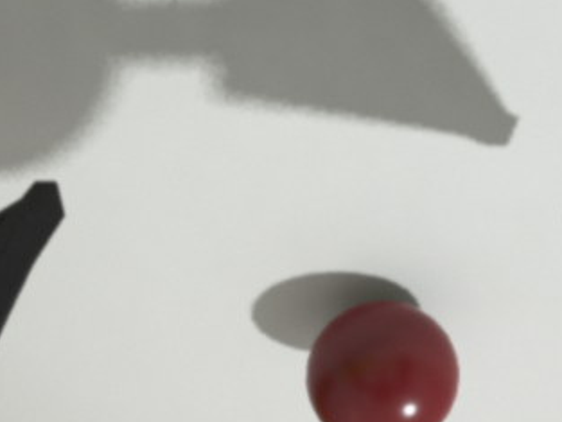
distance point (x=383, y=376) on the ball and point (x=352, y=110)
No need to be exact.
6 cm

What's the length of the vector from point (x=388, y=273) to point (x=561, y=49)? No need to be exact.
7 cm

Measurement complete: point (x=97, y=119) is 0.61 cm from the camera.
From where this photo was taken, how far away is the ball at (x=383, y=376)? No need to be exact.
13 cm

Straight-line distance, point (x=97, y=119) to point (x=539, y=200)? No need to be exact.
10 cm

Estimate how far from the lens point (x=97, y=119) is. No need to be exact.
Roughly 12 cm. The 0.61 cm figure must have the wrong number or unit.

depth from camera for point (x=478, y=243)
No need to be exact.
14 cm

